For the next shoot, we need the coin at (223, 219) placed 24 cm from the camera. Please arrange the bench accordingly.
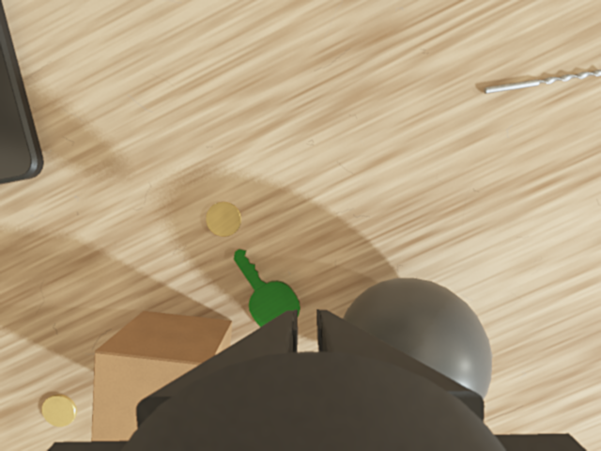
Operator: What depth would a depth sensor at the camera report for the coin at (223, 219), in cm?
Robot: about 19.5 cm
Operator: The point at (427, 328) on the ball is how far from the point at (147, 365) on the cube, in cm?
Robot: about 11.4 cm
